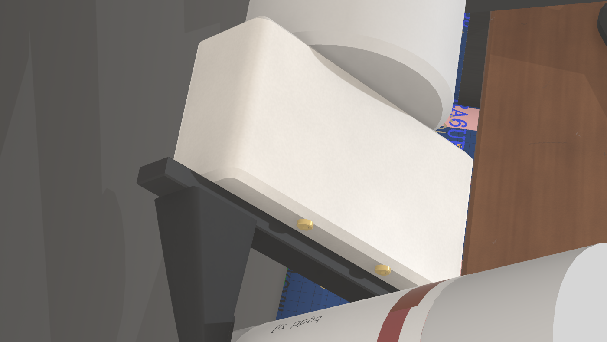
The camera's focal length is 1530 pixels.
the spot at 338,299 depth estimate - 1619 millimetres
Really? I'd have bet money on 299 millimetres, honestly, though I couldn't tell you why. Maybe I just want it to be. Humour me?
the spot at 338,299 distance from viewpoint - 1619 millimetres
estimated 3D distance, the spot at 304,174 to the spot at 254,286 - 920 millimetres
